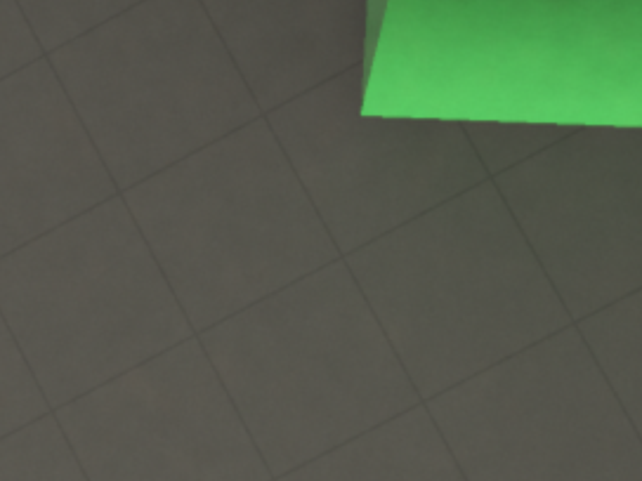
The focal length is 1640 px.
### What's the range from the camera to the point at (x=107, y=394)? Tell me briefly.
The distance between the lens and the point at (x=107, y=394) is 4.7 inches.

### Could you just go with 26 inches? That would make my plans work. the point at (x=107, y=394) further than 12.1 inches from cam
No

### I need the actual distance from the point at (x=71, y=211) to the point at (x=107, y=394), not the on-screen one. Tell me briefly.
The distance from the point at (x=71, y=211) to the point at (x=107, y=394) is 0.6 inches.

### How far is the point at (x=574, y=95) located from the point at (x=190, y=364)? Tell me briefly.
Measured in 3D, the distance from the point at (x=574, y=95) to the point at (x=190, y=364) is 1.3 inches.

